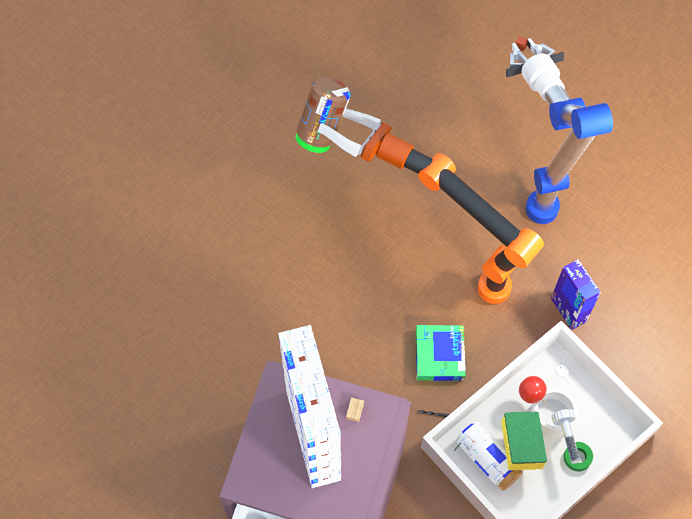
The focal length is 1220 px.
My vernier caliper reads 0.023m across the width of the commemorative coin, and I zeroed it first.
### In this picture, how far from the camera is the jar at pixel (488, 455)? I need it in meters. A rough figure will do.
2.5m

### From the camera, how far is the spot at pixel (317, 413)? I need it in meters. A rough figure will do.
2m

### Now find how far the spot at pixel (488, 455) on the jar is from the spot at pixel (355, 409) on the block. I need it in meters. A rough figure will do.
0.4m

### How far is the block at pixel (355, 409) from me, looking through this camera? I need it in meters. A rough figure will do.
2.3m

